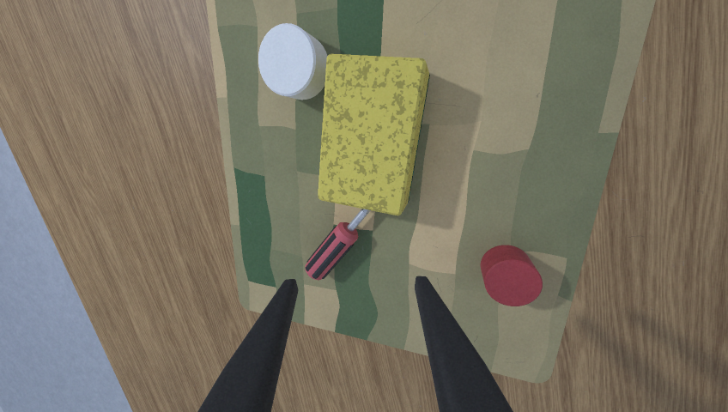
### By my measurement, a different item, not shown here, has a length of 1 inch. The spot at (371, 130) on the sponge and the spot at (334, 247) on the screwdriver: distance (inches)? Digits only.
4.3

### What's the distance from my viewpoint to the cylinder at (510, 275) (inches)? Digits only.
7.6

